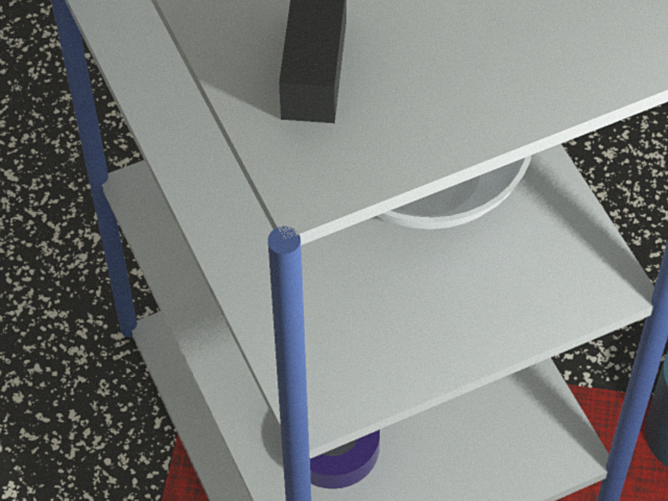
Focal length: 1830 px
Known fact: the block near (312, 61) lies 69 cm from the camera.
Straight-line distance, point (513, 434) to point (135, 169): 29 cm.
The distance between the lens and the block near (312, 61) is 69 cm.
